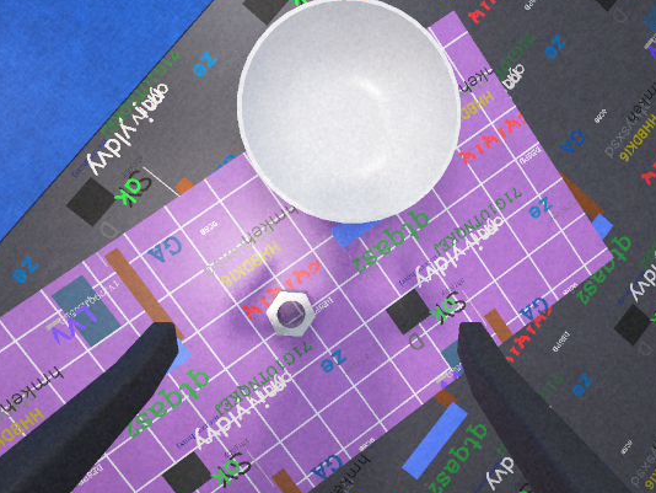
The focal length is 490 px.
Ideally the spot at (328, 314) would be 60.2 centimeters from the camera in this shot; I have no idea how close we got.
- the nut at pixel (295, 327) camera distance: 36.6 centimeters.
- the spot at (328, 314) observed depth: 38.5 centimeters.
